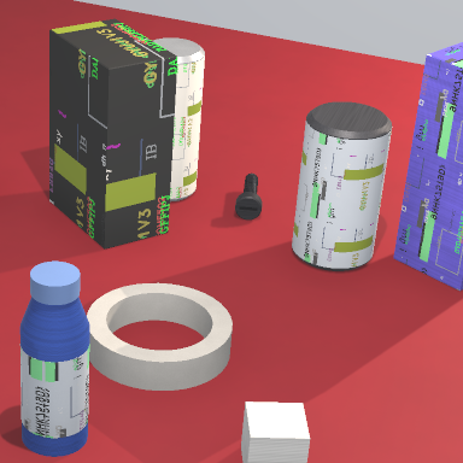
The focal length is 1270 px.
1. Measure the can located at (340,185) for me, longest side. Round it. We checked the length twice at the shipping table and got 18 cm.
18 cm, as you mentioned.
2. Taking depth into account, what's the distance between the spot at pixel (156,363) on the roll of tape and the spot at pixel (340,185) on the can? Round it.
Straight line: 31 cm.
